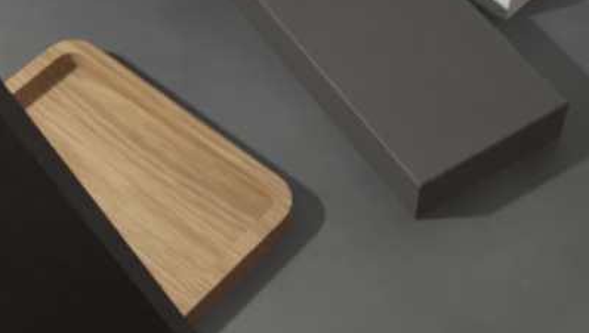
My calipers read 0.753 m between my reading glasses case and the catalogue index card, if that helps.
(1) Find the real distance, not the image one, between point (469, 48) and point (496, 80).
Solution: approximately 0.022 m
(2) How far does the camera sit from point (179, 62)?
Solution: approximately 0.624 m
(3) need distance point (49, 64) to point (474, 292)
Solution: approximately 0.222 m
